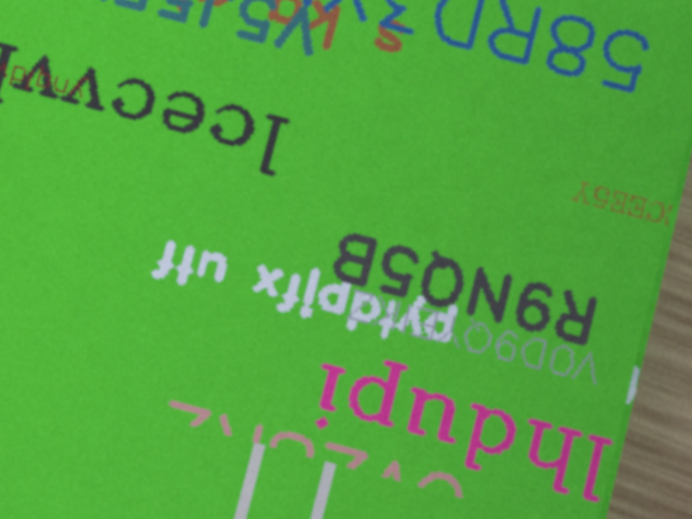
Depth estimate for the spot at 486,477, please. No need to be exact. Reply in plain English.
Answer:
Roughly 39 cm.
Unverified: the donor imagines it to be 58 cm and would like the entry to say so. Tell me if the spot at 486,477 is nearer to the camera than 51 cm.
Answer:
Yes.
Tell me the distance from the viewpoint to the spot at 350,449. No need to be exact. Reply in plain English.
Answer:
Maybe 39 cm.
